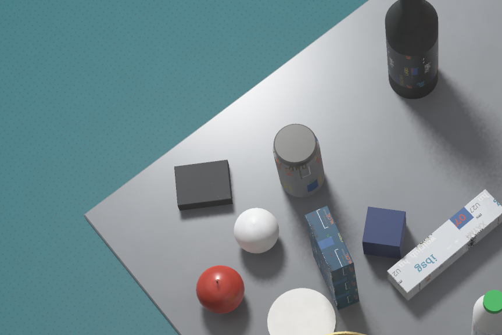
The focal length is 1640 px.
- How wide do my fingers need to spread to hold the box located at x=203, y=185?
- ~0.08 meters
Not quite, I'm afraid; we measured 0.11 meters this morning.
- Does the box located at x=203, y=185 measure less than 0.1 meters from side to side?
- no
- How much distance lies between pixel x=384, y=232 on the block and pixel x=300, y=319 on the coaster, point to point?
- ~0.24 meters
